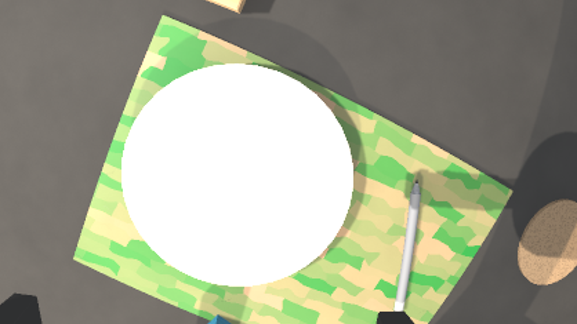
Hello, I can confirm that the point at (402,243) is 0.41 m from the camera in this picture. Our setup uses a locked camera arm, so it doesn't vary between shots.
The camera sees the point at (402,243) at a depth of 0.41 m.
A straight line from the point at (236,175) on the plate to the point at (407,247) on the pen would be 0.17 m long.
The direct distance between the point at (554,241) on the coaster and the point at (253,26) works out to 0.38 m.
